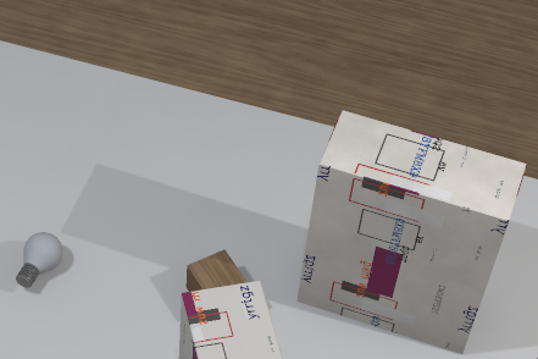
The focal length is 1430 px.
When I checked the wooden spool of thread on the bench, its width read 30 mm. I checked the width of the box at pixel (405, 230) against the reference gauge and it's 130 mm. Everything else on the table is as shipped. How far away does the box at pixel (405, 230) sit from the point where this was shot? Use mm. 981 mm
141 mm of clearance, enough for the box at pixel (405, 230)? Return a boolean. true
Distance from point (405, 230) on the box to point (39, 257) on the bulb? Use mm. 282 mm
